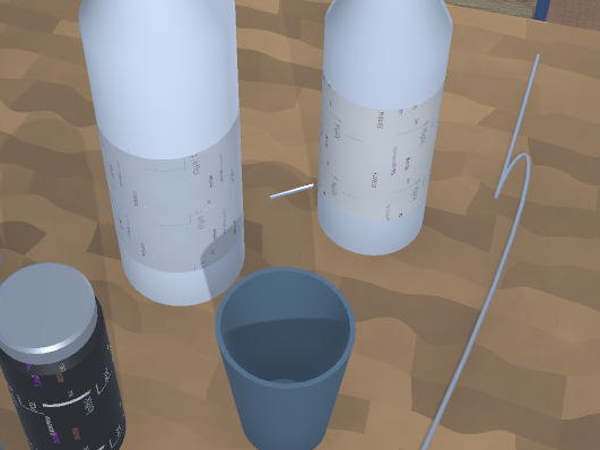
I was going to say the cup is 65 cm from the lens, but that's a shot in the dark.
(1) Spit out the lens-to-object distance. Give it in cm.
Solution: Maybe 67 cm.
